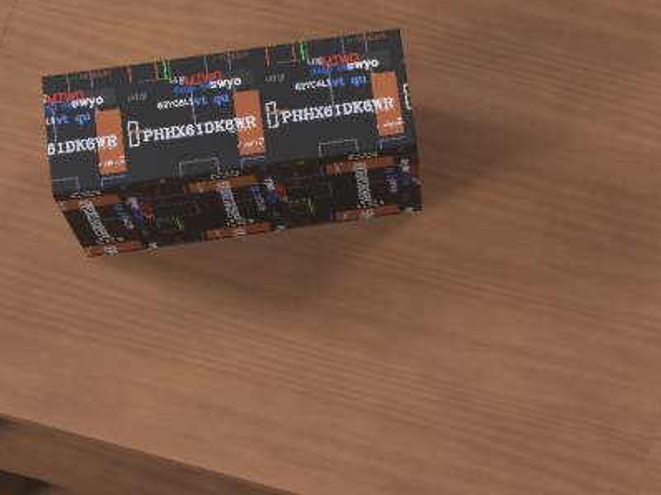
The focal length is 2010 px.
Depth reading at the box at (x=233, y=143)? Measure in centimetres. Approximately 93.1 cm.
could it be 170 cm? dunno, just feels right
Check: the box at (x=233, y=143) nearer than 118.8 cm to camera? Yes.
